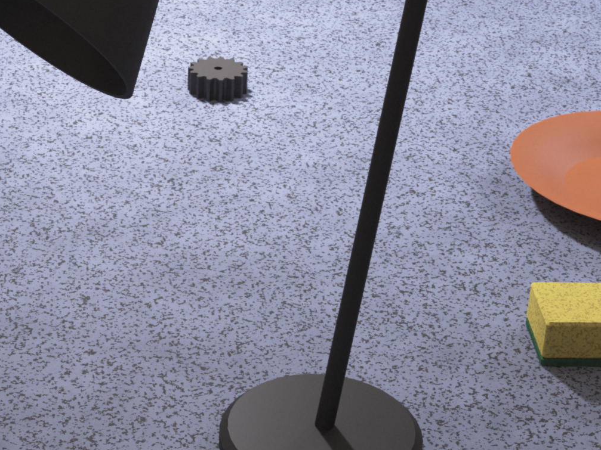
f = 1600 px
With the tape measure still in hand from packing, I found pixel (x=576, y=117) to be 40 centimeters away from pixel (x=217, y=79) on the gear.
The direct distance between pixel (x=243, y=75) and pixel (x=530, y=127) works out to 33 centimeters.
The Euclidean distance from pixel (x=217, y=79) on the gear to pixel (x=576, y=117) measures 40 centimeters.
